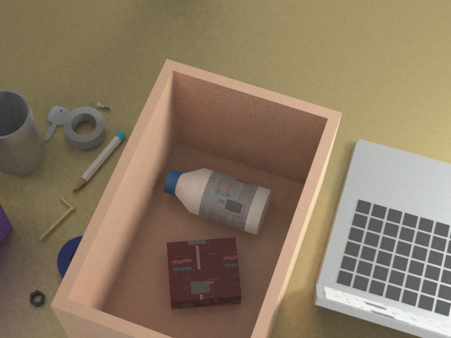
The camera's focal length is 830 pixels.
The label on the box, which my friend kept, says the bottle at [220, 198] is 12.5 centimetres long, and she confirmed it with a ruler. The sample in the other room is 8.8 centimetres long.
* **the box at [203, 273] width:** 8 centimetres
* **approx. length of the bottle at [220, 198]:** 12.5 centimetres
